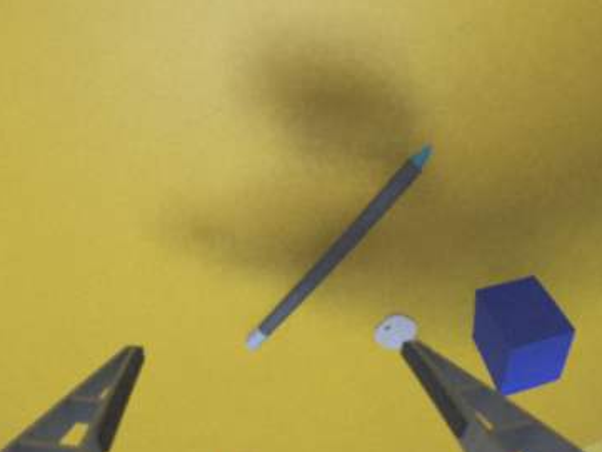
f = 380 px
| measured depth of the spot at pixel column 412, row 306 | 8.4 inches |
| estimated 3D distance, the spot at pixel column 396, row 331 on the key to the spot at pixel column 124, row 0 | 8.8 inches |
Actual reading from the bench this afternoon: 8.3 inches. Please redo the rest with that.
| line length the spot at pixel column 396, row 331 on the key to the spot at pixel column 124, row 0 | 8.3 inches |
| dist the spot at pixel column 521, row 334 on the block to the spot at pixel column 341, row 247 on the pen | 3.9 inches |
